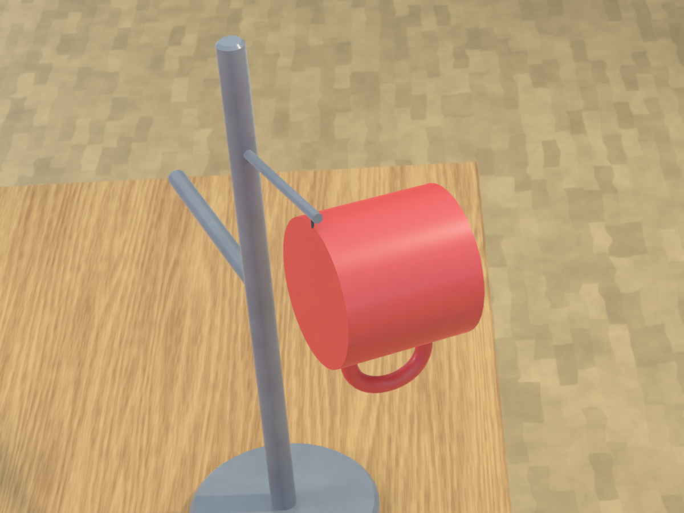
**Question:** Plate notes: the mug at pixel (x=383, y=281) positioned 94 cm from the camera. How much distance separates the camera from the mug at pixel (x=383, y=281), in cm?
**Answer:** 94 cm

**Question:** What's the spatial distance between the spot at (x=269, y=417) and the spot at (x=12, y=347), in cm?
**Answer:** 31.9 cm

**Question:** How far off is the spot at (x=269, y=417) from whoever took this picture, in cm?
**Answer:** 112.4 cm

